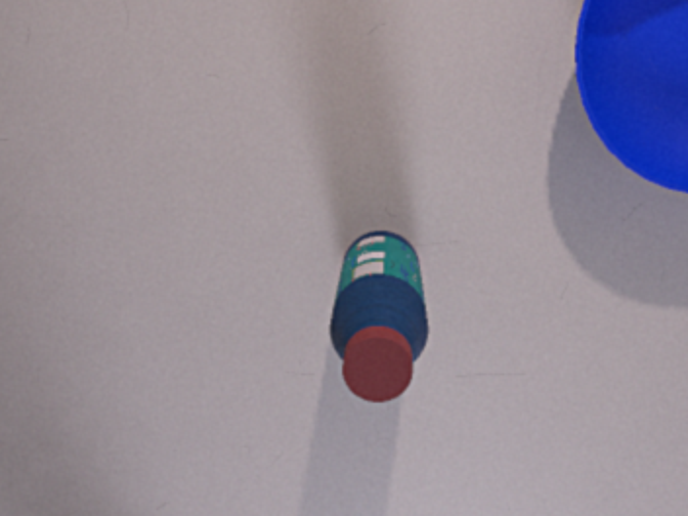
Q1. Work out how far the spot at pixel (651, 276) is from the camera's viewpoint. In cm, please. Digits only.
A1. 43.8

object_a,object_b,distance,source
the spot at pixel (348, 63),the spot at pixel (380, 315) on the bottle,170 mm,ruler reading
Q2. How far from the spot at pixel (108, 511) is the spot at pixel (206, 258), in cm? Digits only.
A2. 20.9

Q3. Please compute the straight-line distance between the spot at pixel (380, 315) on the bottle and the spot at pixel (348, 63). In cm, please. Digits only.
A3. 17

